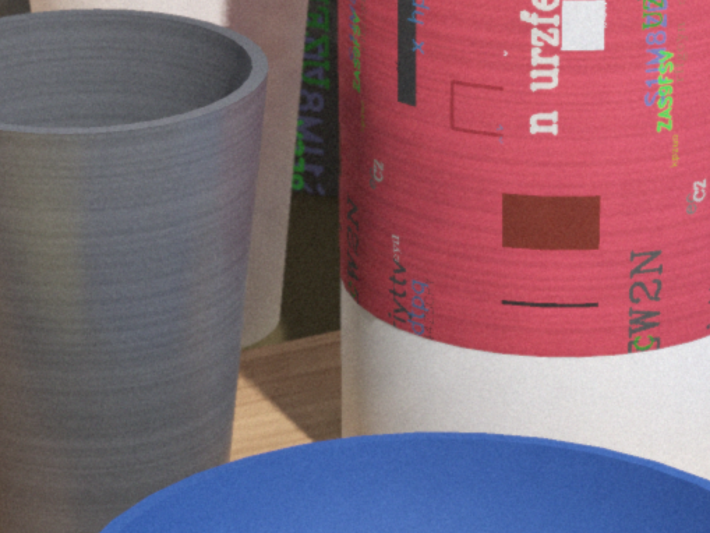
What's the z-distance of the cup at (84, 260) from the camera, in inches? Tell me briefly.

26.4 inches or so.

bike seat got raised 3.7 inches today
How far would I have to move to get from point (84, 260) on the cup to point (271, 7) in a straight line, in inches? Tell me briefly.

4.9 inches or so.

